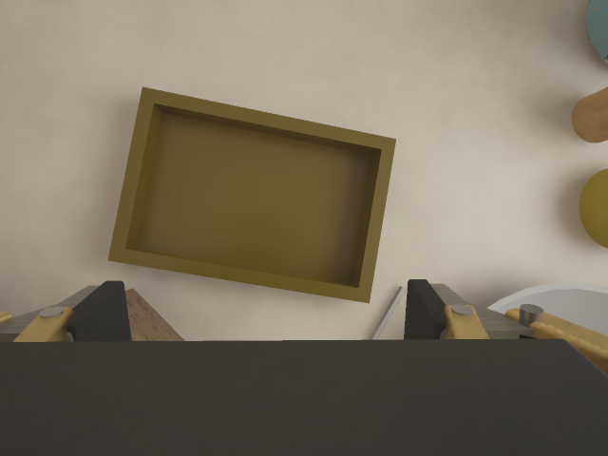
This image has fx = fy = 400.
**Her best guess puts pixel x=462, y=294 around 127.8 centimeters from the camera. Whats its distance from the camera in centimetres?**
20.3 centimeters, roughly.

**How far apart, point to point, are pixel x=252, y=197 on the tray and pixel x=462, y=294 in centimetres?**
It comes to 11.6 centimeters.

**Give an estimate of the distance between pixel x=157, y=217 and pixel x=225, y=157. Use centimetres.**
Around 4.2 centimeters.

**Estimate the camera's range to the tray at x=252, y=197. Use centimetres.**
I'd say 19.1 centimeters.

